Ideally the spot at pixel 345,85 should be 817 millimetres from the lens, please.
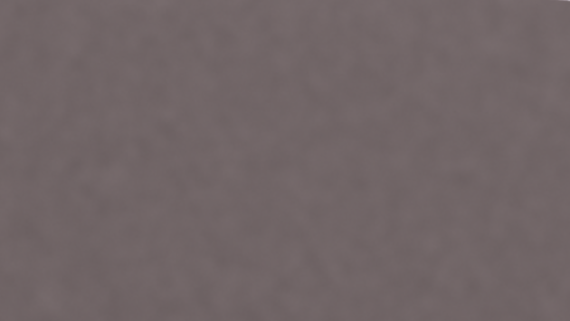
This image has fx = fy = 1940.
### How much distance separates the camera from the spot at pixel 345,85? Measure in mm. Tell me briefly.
Roughly 613 millimetres from the viewpoint.

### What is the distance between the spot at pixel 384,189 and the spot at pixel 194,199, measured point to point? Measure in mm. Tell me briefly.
Straight line: 66 millimetres.

